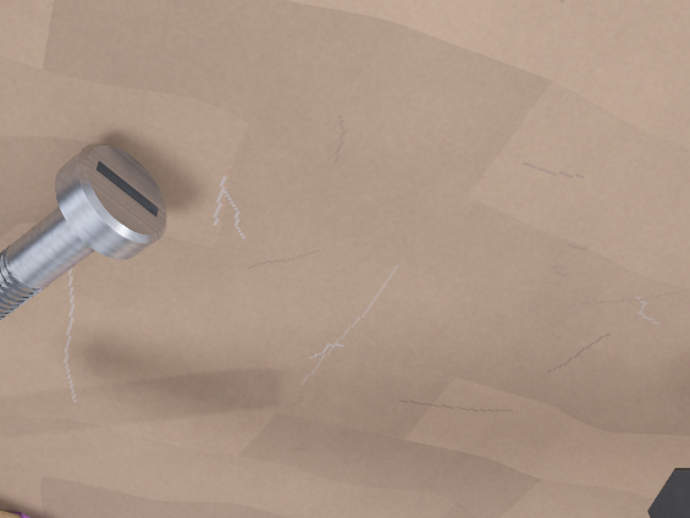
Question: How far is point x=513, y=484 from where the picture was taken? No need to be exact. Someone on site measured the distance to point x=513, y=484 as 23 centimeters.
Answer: 23 centimeters.

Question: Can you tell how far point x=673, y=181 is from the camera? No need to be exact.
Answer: ~15 centimeters.

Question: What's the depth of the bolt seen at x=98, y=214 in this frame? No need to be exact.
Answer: ~12 centimeters.

